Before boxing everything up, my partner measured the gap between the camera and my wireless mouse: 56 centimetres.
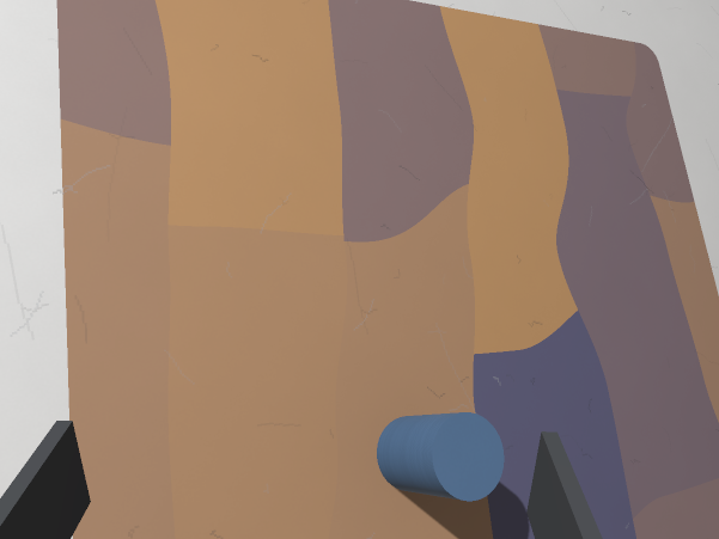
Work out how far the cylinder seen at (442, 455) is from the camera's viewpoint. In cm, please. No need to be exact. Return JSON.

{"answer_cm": 17}

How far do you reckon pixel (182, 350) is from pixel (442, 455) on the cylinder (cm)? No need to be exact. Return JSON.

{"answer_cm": 8}

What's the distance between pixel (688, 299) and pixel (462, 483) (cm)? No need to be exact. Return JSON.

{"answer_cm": 17}

